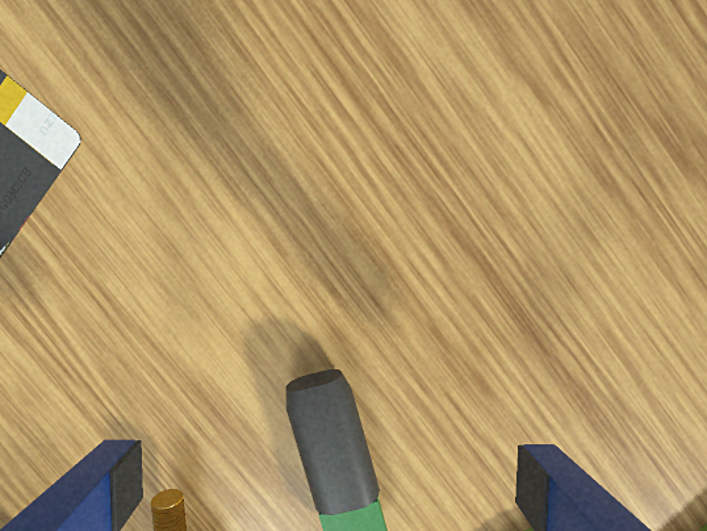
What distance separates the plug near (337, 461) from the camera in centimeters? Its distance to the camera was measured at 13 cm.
13 cm
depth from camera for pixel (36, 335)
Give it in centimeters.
13.9 cm
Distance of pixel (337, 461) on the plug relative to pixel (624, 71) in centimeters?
13.8 cm
